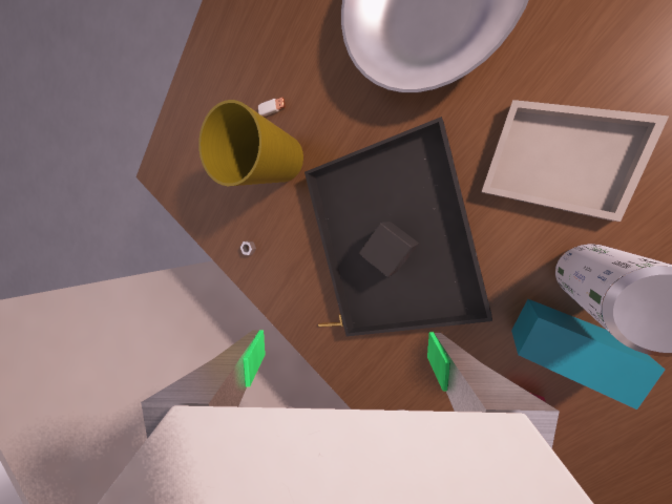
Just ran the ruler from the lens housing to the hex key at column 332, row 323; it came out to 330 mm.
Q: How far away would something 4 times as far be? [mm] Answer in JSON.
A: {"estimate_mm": 1320}
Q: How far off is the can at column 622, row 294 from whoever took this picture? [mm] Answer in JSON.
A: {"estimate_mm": 141}
